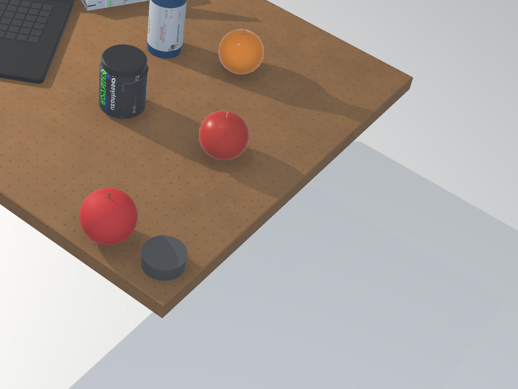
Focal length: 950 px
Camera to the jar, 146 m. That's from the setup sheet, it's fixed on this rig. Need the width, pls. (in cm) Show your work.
146 m can't be right, so I'll go by the picture.
Distance ≈ 145.7 cm
Edge pixels: (99, 81), (147, 82)
Size in the image = √((147 − 99)² + (82 − 81)²) = 48 px
Physical size = distance × size in the image ÷ focal length = 145.7 × 48 ÷ 950 = 7.4 cm
